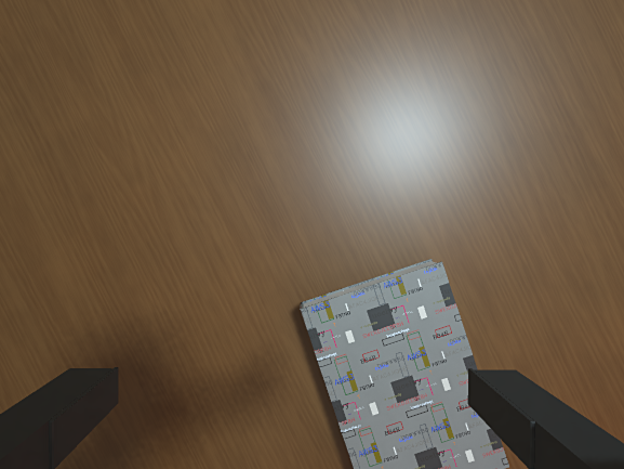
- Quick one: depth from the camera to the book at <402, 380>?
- The camera depth at the book at <402, 380> is 370 millimetres.
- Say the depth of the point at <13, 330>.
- The camera depth at the point at <13, 330> is 387 millimetres.
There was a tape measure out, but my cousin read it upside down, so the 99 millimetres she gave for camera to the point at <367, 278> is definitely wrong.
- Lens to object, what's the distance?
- The point at <367, 278> is at a depth of 397 millimetres.
